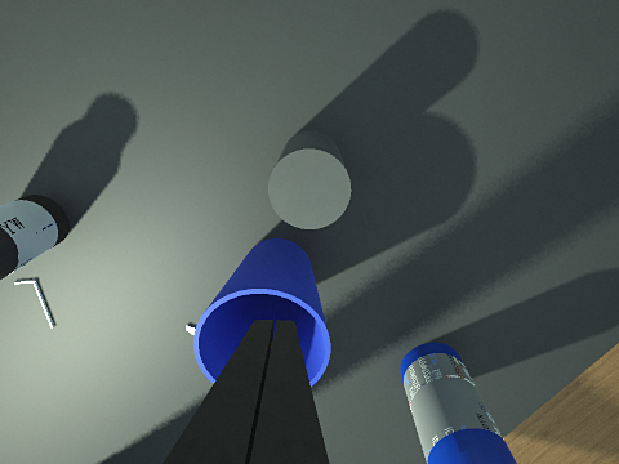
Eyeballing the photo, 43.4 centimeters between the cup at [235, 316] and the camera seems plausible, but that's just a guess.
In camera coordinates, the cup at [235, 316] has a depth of 28.4 centimeters.
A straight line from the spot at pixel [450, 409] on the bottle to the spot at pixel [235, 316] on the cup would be 17 centimeters long.
